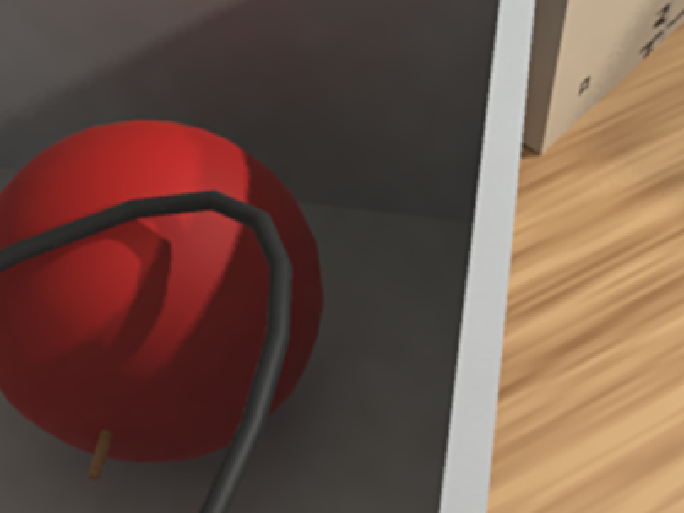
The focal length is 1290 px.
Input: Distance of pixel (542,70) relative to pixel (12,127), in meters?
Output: 0.142
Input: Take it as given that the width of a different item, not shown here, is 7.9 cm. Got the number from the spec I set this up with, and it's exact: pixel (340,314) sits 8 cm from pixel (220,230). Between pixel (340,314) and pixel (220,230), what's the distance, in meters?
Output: 0.08
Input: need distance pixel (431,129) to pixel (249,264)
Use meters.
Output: 0.081
